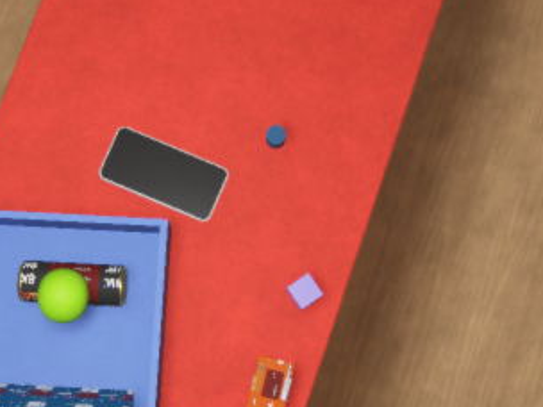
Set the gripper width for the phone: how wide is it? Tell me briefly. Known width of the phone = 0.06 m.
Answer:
The phone measures 0.06 m across.
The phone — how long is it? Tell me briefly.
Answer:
The overall length of the phone works out to 0.12 m.
